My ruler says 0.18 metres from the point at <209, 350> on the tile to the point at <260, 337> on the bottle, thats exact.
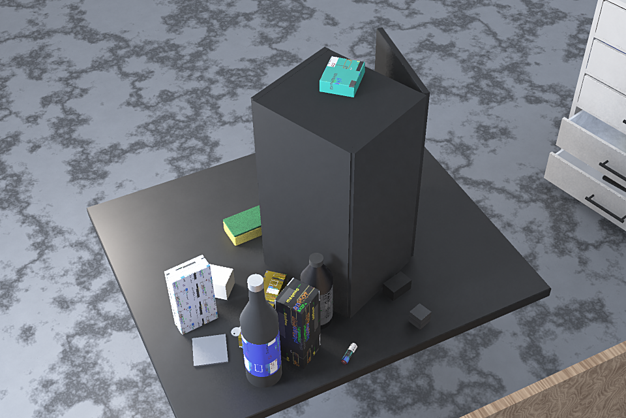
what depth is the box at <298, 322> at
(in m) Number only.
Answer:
1.35
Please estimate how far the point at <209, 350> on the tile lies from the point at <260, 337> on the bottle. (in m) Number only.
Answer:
0.18
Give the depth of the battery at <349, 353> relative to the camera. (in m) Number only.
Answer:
1.45
